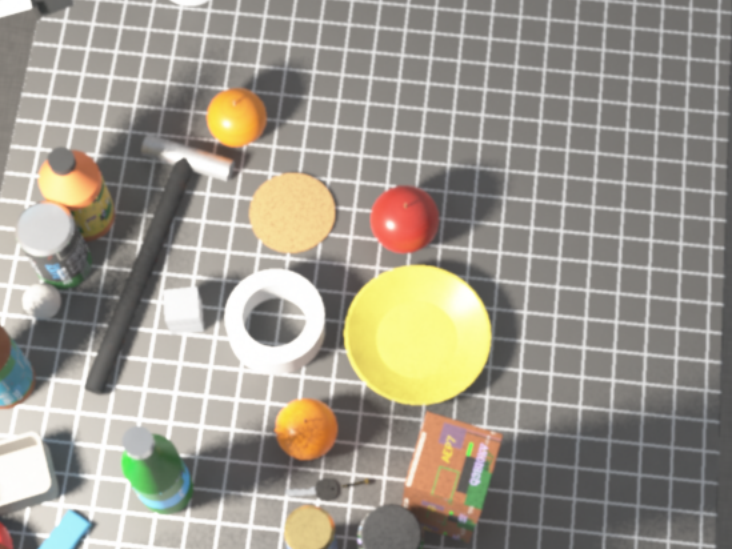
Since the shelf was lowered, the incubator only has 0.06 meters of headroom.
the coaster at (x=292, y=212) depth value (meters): 1.78
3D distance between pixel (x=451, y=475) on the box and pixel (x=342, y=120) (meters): 0.54
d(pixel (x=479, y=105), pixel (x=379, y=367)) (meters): 0.36
